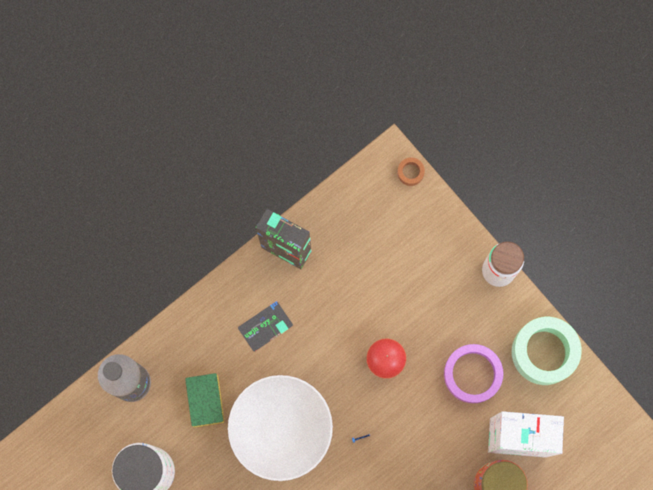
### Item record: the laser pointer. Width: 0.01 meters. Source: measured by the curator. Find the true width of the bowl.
0.18 meters

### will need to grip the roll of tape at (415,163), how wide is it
0.05 meters

